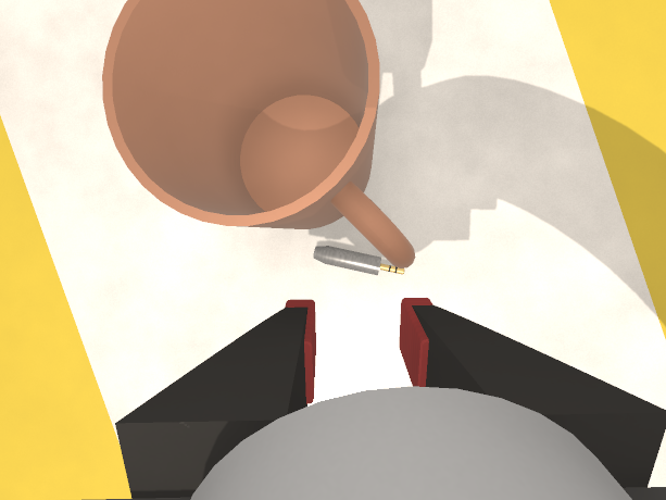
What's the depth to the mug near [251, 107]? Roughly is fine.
Roughly 19 centimetres
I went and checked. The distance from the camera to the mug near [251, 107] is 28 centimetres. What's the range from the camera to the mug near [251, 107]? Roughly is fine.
28 centimetres
